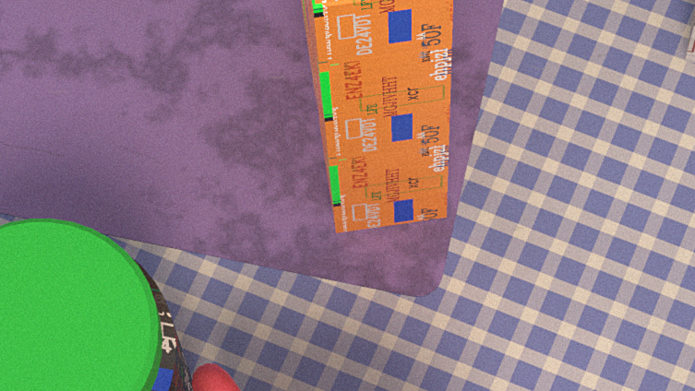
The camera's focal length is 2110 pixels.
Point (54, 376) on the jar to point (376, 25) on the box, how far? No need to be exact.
roughly 14 cm
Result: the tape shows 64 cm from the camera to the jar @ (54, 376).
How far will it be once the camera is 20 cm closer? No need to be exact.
44 cm
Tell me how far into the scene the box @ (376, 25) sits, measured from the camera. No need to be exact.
roughly 61 cm
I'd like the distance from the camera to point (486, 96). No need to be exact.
roughly 78 cm
